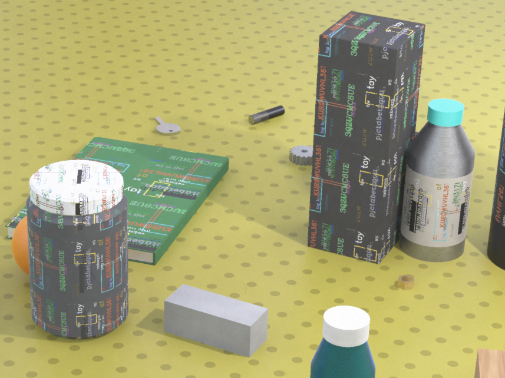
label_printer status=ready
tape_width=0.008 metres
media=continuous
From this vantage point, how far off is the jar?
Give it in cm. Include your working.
Actual size: about 14.0 cm
Edge pixels: (76, 160), (78, 339)
Size in the image = sqrt((78 - 76)^2 + (339 - 160)^2) = 179 px
Focal length: about 1430 px
Distance = focal length * actual size / size in the image = 1430 * 14.0 / 179 = 111.8 cm
